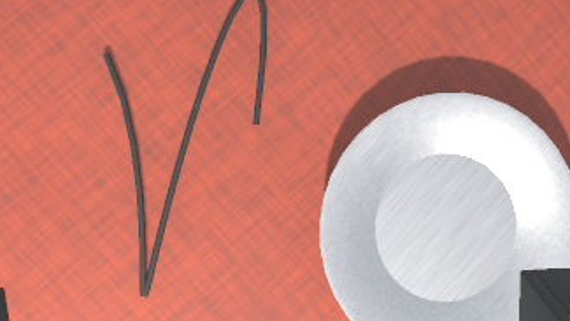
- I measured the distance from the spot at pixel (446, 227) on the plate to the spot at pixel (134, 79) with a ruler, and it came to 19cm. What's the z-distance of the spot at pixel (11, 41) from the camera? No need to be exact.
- 34cm
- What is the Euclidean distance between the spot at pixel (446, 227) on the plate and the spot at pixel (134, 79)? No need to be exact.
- 19cm
